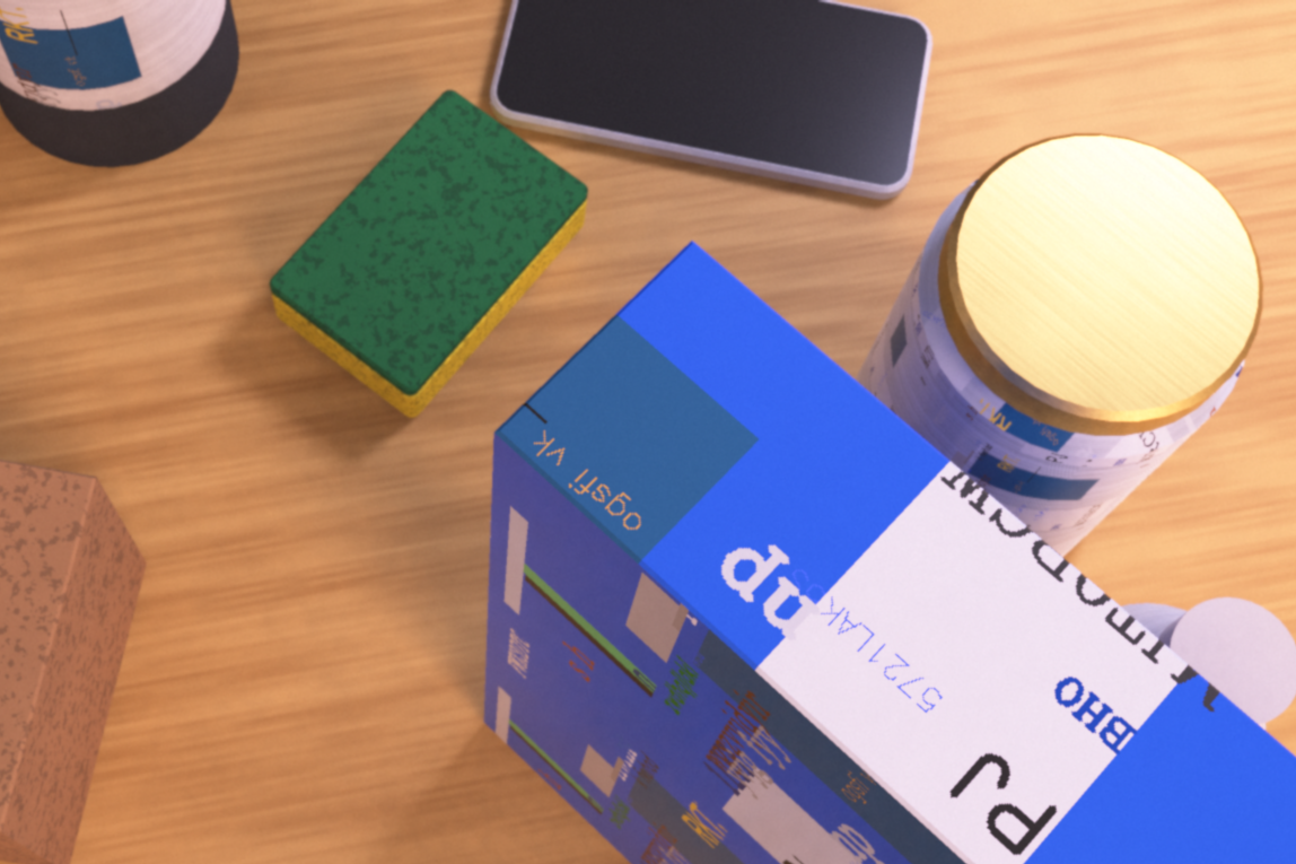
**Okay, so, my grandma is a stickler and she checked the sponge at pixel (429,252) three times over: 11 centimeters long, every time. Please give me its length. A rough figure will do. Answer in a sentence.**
The true length of the sponge at pixel (429,252), not its pixel size, is 11 centimeters.

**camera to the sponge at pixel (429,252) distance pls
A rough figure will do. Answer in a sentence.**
The camera depth at the sponge at pixel (429,252) is 70 centimeters.

